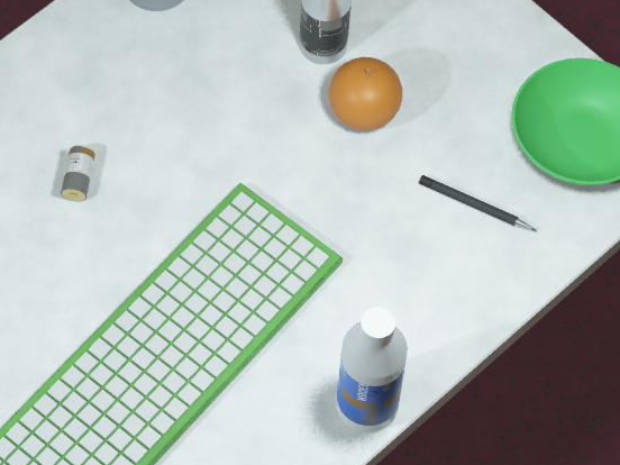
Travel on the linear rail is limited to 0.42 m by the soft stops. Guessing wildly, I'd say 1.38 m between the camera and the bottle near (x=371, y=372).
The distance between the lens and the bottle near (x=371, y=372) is 2.07 m.
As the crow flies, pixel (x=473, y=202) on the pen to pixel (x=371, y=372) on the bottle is 0.29 m.
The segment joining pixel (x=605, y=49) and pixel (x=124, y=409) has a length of 1.29 m.
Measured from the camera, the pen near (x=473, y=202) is 2.29 m away.
